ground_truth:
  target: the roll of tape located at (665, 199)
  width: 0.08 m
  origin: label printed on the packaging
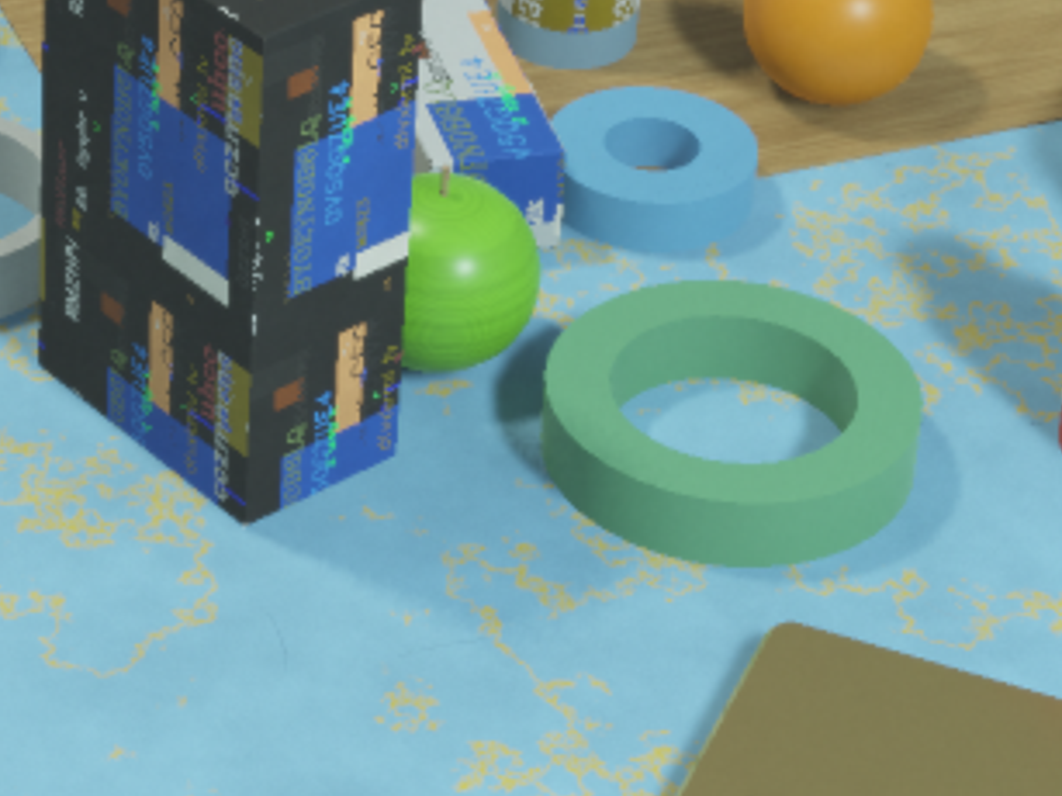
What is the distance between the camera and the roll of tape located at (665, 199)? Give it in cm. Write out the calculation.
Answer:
Actual size = 8.0 cm (as stated)
Edge pixels: (565, 169), (755, 169)
Size in pixels = 755 − 565 = 190 px
Focal length ≈ 4980 px
Depth = focal length × actual size / size in pixels = 4980 × 8.0 / 190 = 209.7 cm
